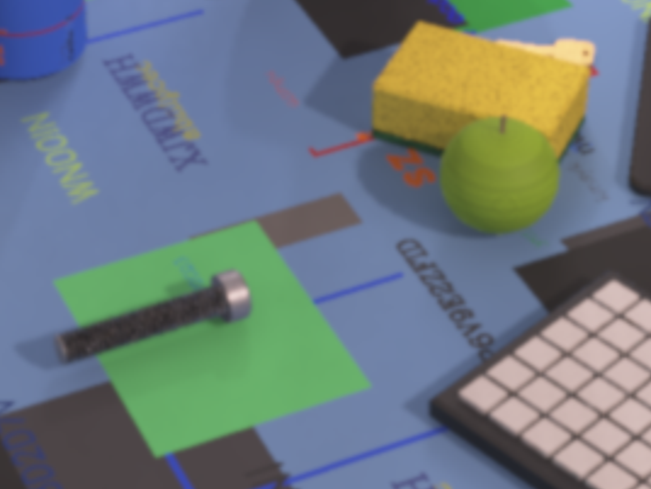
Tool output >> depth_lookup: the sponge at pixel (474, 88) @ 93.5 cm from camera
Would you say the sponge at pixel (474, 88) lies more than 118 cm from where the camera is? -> nope
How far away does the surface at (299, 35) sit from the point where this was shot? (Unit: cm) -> 100.4 cm
